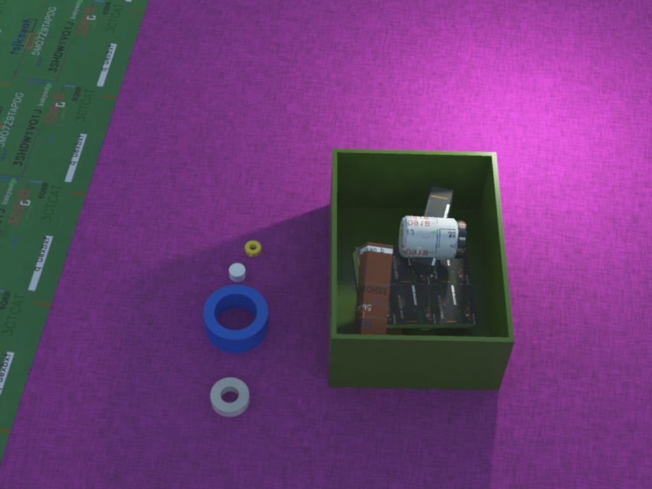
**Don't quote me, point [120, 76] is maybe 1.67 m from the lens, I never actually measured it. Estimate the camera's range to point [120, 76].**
3.52 m

